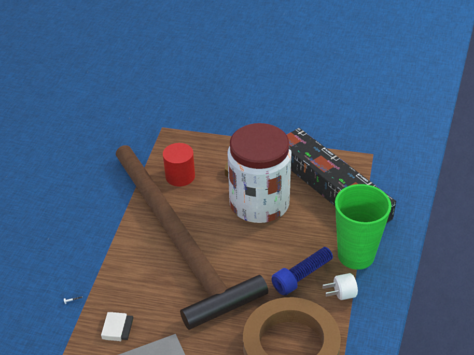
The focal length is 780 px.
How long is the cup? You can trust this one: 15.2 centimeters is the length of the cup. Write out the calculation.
Actual span: about 15.2 cm (as stated)
There's nothing to calculate: the length is 15.2 cm.
